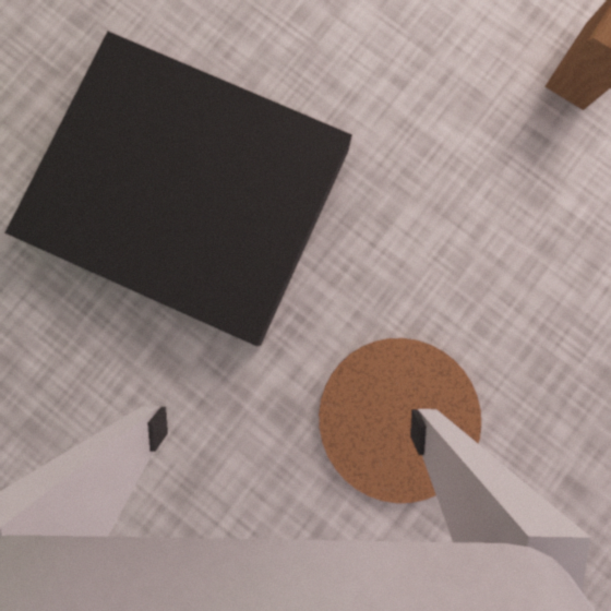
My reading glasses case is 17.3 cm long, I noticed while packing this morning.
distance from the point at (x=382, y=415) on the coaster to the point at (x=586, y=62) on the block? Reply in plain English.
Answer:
Measured point to point, the point at (x=382, y=415) on the coaster and the point at (x=586, y=62) on the block are 22.8 cm apart.
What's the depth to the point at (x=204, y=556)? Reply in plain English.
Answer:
Relative to the camera, the point at (x=204, y=556) sits at a depth of 6.6 cm.
